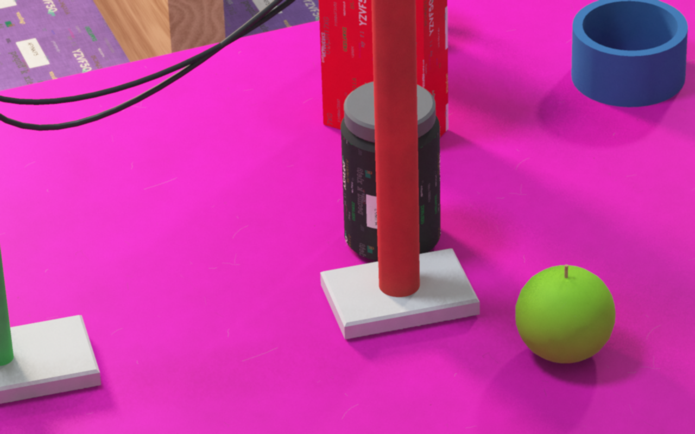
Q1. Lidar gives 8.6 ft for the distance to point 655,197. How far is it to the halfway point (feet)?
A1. 4.3 ft.

